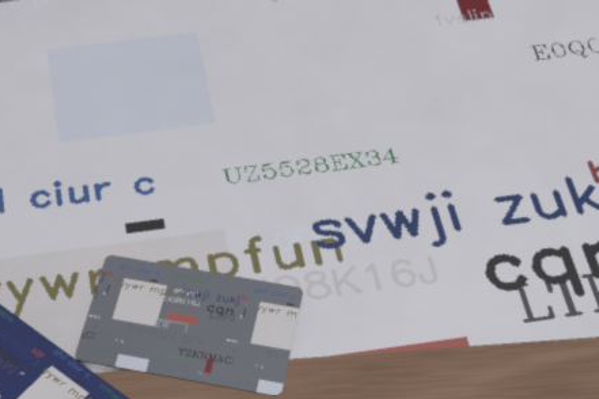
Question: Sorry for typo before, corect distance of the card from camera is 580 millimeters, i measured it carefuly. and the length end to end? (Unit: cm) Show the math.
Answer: Depth = 58.0 cm (your figure)
Endpoints: (90, 306), (291, 342)
Size in pixels = √((291 - 90)² + (342 - 306)²) = 204 px
Focal length ≈ 1390 px
Real size = depth · size in pixels / focal length = 58.0 · 204 / 1390 = 8.5 cm
